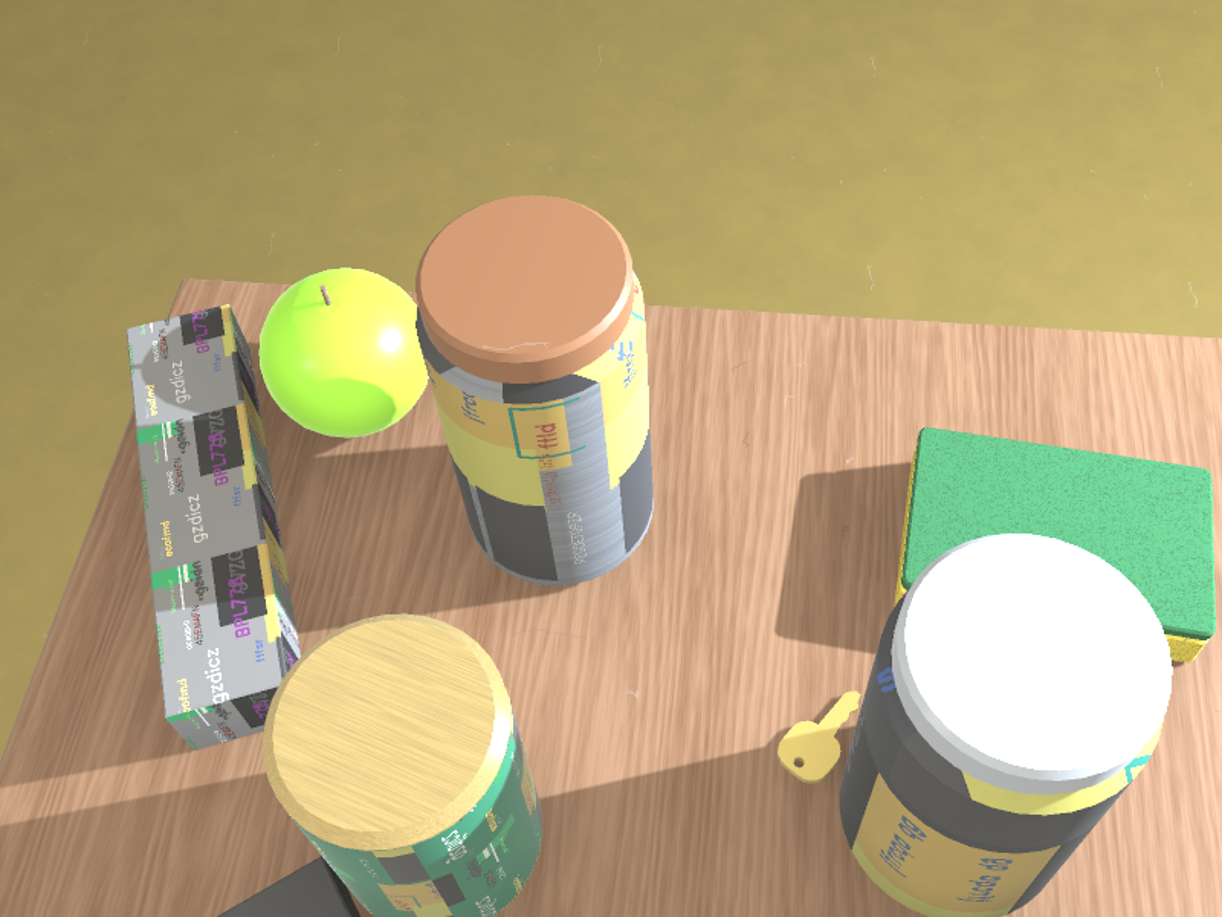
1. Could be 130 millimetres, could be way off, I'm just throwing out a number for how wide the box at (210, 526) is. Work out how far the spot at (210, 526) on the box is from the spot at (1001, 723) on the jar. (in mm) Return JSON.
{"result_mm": 314}
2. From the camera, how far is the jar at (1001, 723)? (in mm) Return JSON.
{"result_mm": 347}
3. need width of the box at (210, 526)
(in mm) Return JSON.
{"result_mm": 49}
